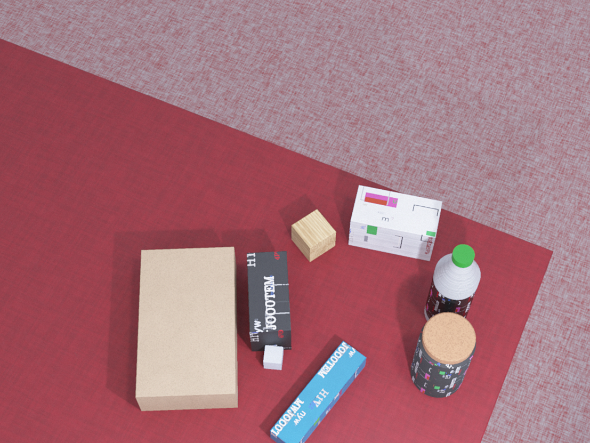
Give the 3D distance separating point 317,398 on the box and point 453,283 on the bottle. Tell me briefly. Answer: approx 0.26 meters
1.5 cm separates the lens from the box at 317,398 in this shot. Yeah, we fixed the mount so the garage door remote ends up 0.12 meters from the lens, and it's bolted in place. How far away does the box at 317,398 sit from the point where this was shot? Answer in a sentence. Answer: 1.5 cm can't be right. It looks like about 1.46 meters.
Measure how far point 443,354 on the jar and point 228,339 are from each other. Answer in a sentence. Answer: They're about 0.31 meters apart.
